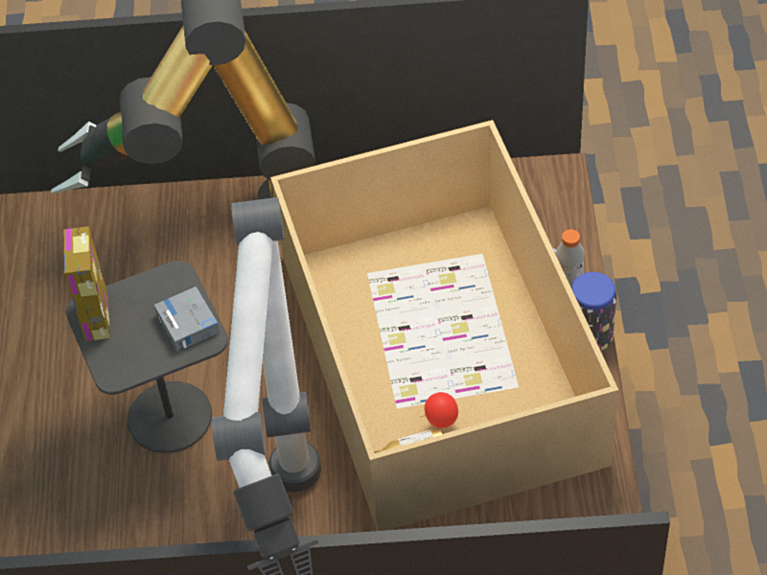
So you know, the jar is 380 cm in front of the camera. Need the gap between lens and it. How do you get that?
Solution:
Depth = 380.0 cm (given)
Answer: 380.0 cm
